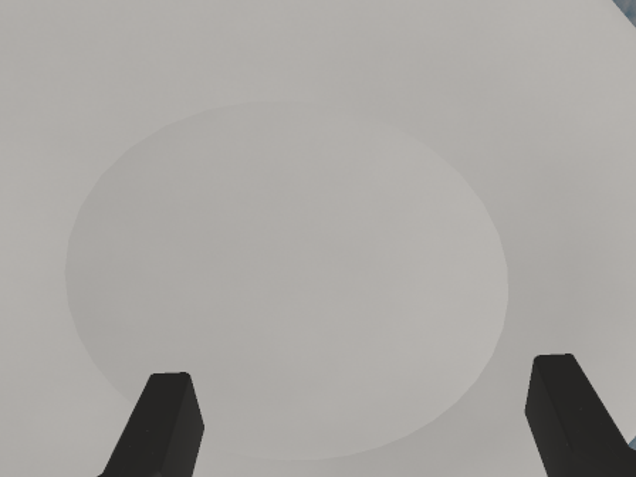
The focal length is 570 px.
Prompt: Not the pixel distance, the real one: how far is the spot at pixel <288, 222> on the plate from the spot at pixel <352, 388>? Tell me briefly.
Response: approx 0.072 m

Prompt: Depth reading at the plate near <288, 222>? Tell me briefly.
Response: Roughly 0.174 m from the viewpoint.

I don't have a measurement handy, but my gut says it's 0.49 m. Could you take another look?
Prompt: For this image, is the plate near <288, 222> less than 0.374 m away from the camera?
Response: yes

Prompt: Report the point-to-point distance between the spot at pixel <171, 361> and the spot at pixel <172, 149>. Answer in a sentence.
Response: I'd say 0.079 m.

